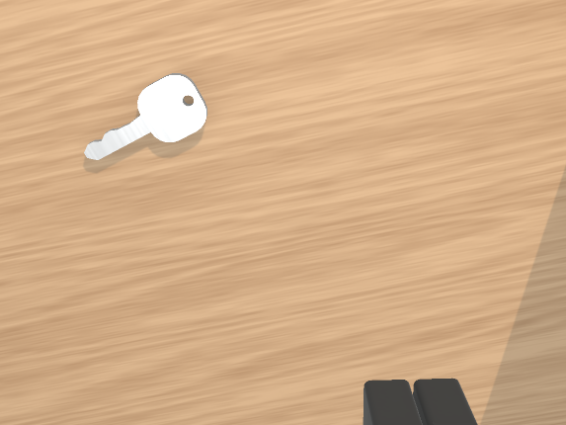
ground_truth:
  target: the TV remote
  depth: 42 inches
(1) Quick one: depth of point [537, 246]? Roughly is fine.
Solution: approximately 10 inches
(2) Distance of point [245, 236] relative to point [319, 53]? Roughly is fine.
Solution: approximately 3 inches
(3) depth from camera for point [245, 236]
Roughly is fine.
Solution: approximately 10 inches
